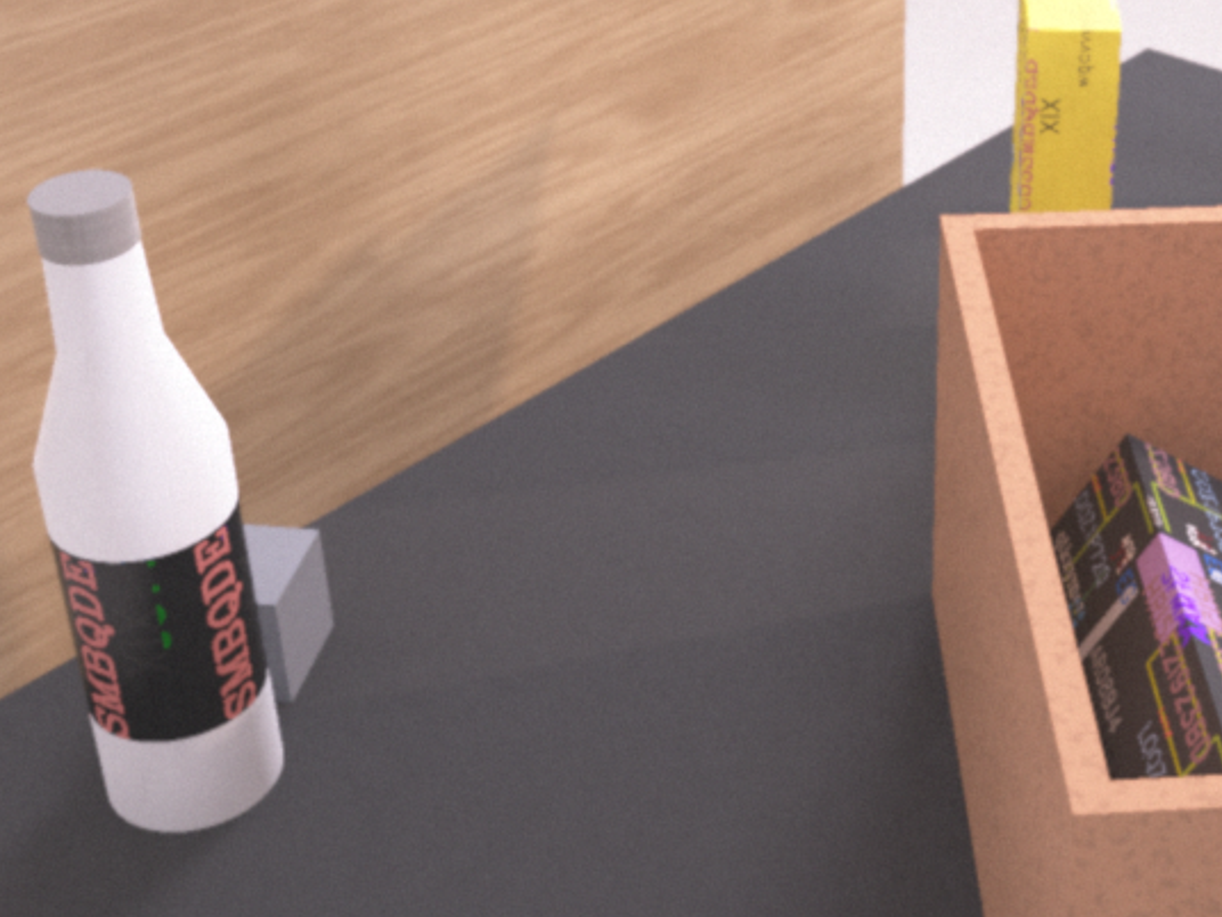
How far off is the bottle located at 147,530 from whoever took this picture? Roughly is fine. approx. 67cm
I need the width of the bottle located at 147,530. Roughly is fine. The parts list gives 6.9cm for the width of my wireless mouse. approx. 6cm
